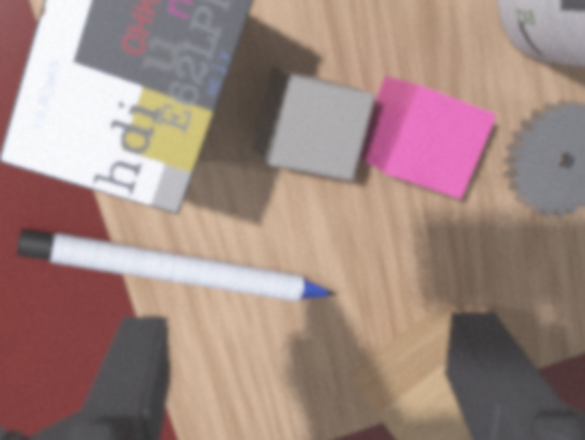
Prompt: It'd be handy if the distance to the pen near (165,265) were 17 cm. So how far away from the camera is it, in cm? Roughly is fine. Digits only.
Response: 29

